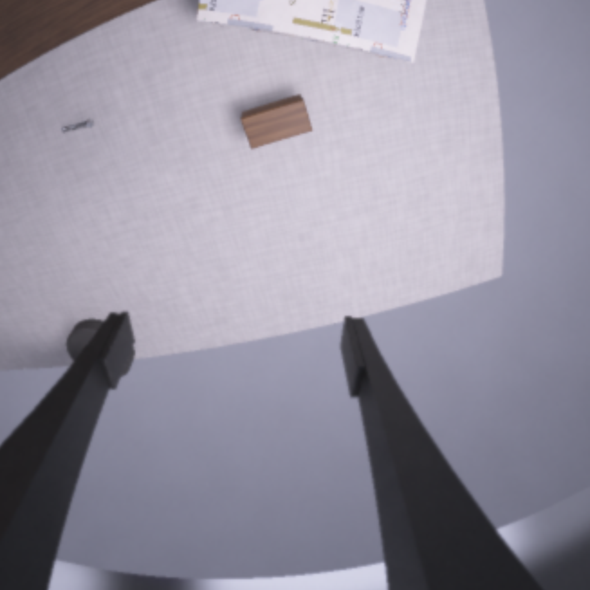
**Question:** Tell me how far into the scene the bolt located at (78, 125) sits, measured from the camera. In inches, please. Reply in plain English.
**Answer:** Its depth is about 12.1 inches.

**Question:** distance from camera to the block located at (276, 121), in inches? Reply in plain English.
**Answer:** The depth is 11.7 inches.

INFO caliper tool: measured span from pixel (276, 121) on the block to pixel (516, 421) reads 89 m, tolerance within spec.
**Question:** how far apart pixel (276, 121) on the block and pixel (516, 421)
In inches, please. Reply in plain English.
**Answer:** I think there's been a mix-up: it looks like 89.4 inches, not 89 m.

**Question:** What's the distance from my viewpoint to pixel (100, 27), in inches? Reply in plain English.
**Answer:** About 10.3 inches.

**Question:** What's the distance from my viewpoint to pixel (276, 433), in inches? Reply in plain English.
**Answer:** About 69.5 inches.

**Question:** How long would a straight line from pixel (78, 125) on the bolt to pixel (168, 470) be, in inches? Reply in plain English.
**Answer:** About 80.8 inches apart.

